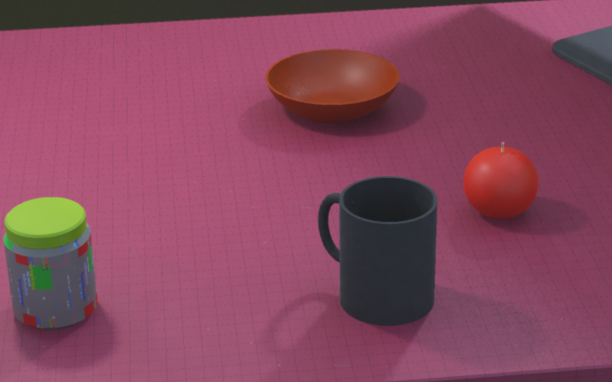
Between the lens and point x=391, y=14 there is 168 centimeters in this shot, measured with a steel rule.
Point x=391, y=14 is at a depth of 168 centimeters.
